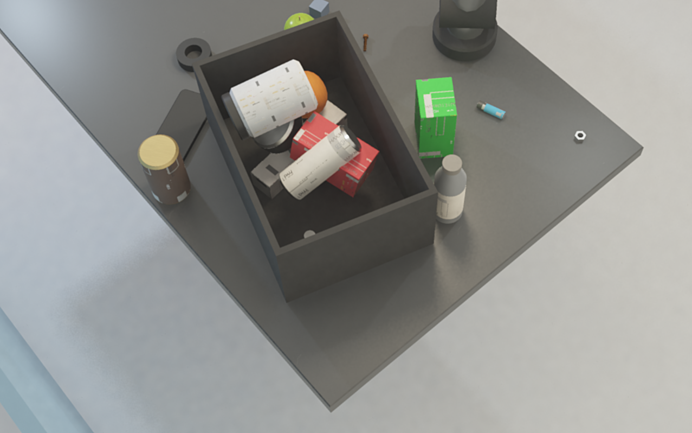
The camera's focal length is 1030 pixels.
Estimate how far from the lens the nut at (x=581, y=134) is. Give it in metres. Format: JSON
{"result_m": 1.76}
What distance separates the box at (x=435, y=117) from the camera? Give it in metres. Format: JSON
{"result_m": 1.65}
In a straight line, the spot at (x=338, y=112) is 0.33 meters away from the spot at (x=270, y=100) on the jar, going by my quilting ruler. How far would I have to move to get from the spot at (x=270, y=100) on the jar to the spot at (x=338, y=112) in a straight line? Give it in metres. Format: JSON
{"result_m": 0.33}
